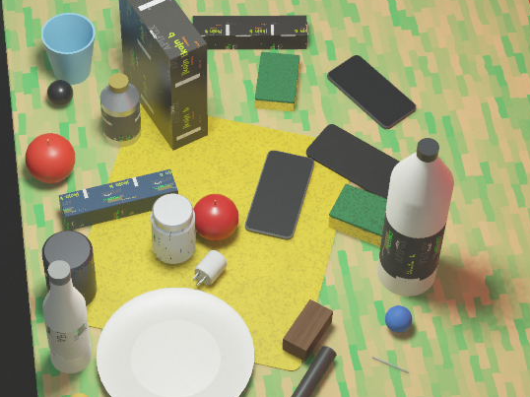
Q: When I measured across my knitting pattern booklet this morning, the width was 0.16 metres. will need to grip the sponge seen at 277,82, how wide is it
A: 0.06 metres
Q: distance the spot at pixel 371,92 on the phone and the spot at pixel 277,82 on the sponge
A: 0.15 metres
